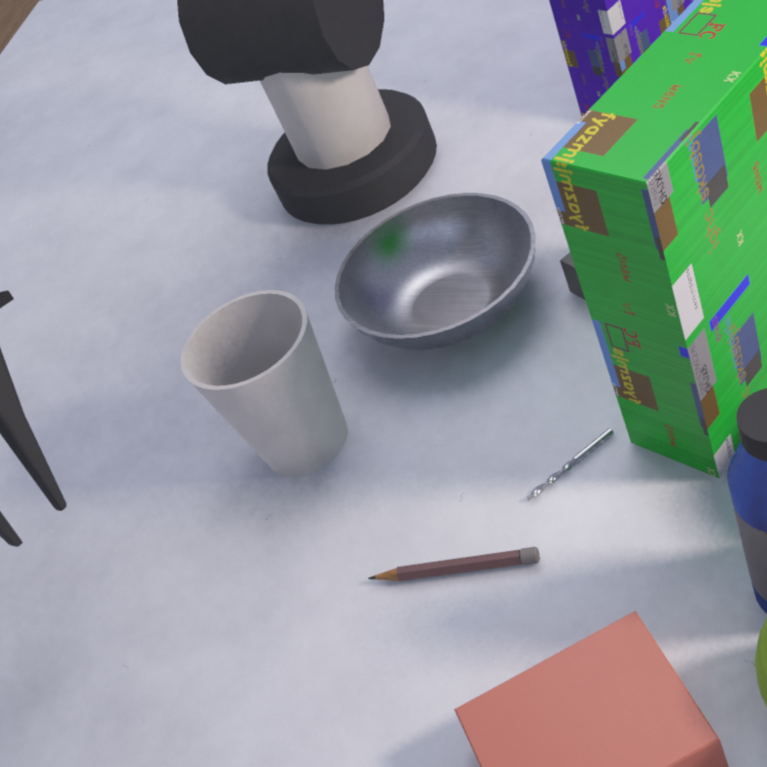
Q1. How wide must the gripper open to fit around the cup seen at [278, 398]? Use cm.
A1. 7 cm

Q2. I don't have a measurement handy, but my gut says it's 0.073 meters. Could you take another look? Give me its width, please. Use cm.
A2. 7 cm

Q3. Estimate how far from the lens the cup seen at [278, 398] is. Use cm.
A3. 68 cm

